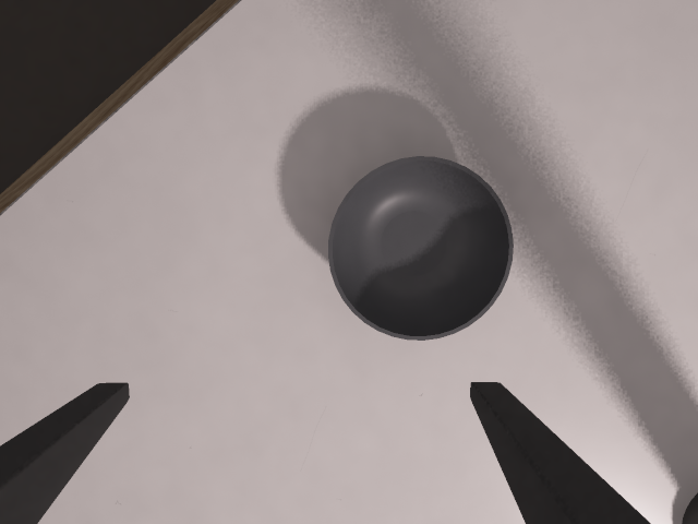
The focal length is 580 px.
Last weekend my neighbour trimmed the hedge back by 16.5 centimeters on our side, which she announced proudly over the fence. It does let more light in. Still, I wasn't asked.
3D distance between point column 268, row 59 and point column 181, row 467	32.7 centimeters
